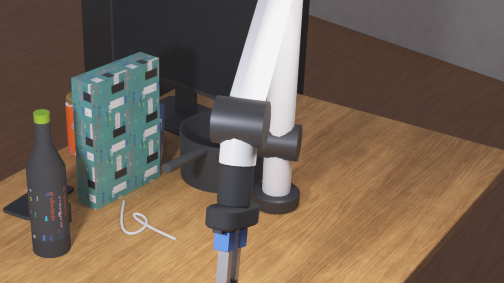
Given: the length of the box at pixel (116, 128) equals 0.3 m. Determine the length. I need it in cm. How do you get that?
True span = 30.0 cm (given)
No estimate is needed, so the answer is 30.0 cm.
